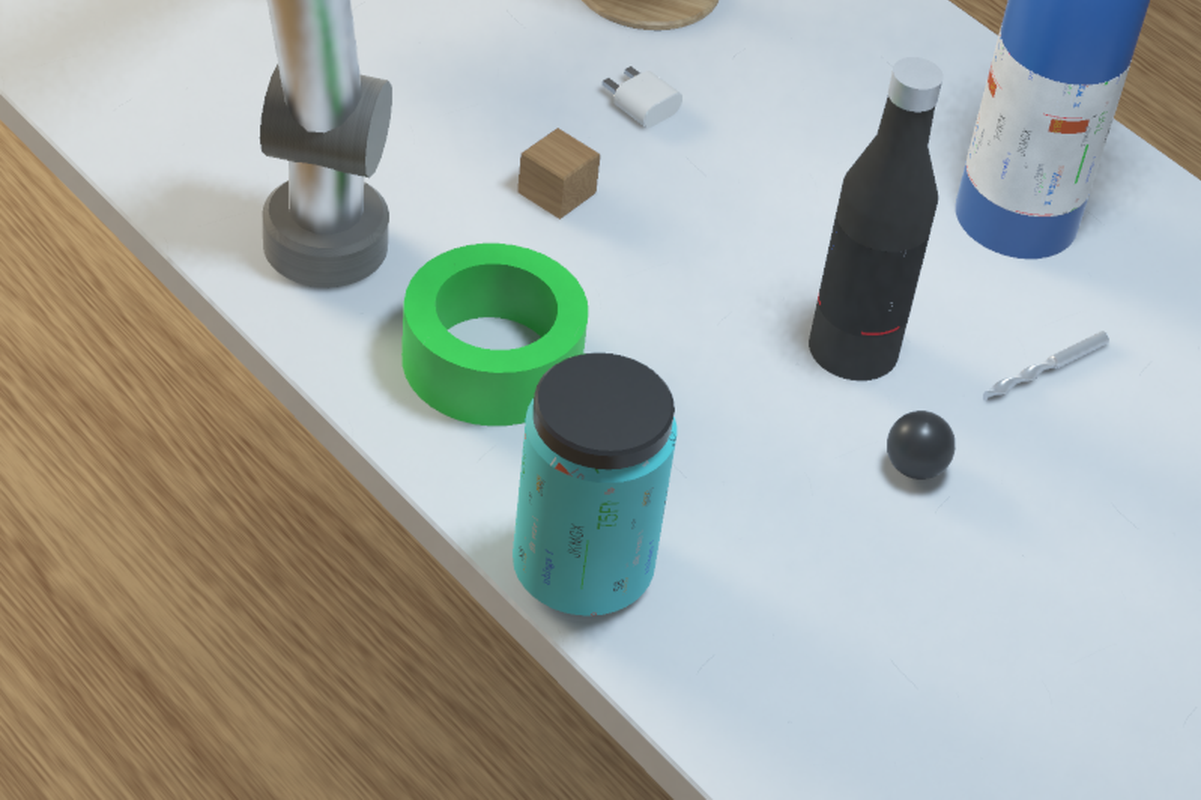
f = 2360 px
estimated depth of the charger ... 1.7 m.
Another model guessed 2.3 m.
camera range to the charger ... 1.7 m.
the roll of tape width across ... 0.1 m.
